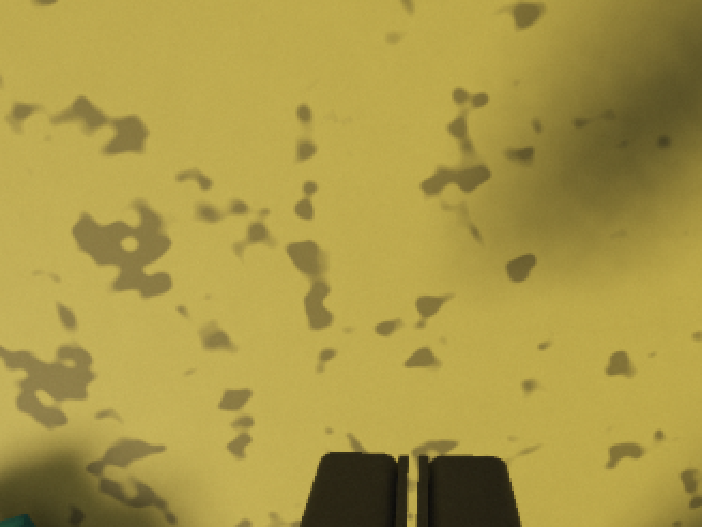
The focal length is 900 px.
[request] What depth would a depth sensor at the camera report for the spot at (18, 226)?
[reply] 10.1 cm.
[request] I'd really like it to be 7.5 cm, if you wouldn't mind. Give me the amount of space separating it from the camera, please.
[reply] Somewhere near 10.1 cm.
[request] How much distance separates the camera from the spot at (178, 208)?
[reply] The camera is 9.9 cm from the spot at (178, 208).
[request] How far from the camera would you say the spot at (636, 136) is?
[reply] The depth is 9.4 cm.
